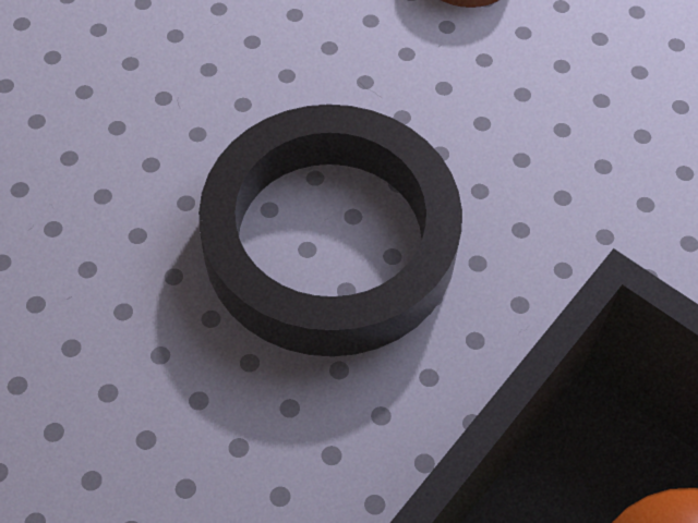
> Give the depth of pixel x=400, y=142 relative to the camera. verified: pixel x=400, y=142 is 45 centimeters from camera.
45 centimeters
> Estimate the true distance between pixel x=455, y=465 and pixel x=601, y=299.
Approx. 7.1 centimeters
